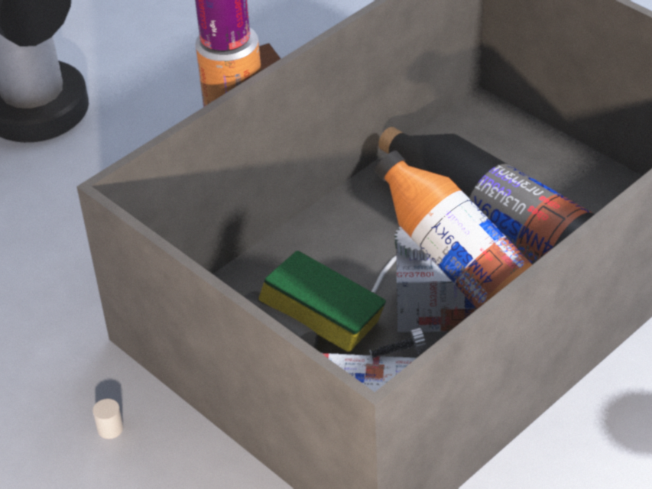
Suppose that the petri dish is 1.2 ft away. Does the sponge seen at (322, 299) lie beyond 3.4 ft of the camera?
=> yes
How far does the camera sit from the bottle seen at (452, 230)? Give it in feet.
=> about 4.7 ft
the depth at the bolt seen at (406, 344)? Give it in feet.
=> about 4.8 ft
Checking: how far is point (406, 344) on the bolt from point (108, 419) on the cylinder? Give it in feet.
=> about 1 ft
